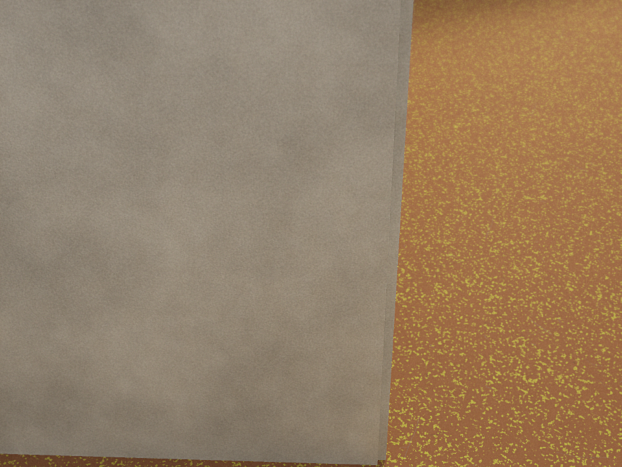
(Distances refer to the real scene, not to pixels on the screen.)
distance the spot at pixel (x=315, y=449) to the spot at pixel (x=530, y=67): 43.1 centimeters
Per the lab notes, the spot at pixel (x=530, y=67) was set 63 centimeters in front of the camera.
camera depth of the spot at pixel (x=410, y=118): 55.9 centimeters
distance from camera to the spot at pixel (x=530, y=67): 63 centimeters
